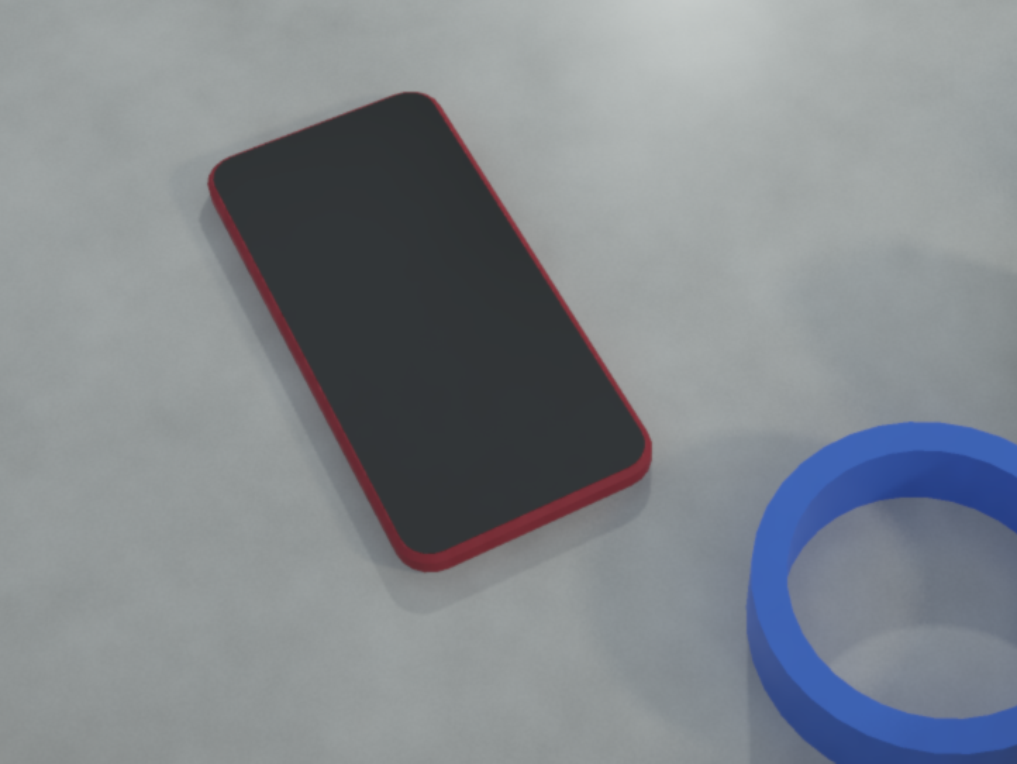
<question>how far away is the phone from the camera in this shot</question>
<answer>approximately 55.6 centimeters</answer>
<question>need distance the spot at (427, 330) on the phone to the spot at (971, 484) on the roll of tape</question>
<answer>approximately 15.8 centimeters</answer>
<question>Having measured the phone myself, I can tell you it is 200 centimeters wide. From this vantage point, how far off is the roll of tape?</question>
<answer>approximately 52.3 centimeters</answer>
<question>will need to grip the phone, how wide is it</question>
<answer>Roughly 7.6 centimeters. The 200 centimeters figure must have the wrong number or unit.</answer>
